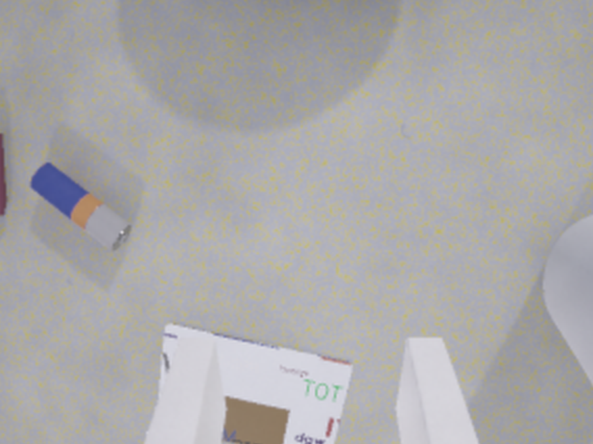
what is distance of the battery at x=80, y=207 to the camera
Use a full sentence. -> The camera sees the battery at x=80, y=207 at a depth of 21.1 centimeters.
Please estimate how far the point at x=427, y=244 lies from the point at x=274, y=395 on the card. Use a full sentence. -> As the crow flies, the point at x=274, y=395 on the card to the point at x=427, y=244 is 9.5 centimeters.
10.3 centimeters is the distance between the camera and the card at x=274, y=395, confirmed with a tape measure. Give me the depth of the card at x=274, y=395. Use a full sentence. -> Seen from the camera, the card at x=274, y=395 lies at a depth of 10.3 centimeters.
